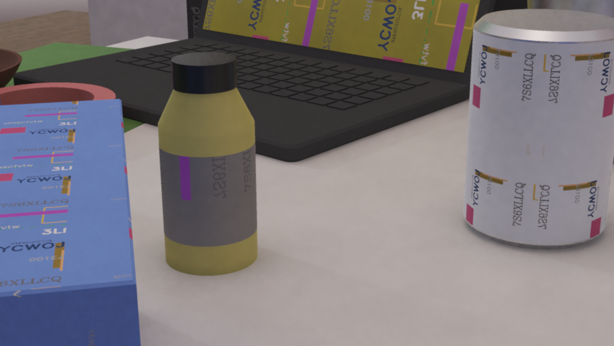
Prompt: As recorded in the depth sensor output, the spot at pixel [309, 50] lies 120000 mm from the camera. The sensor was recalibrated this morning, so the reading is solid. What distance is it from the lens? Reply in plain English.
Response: That 120000 mm doesn't fit this picture. I'd estimate 846 mm.

